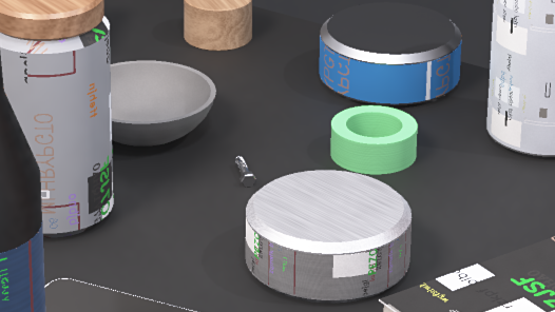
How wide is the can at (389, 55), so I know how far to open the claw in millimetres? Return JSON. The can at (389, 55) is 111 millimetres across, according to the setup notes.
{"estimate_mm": 111}
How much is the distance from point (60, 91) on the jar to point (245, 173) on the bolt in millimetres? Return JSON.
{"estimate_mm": 187}
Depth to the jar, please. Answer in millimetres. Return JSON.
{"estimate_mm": 1528}
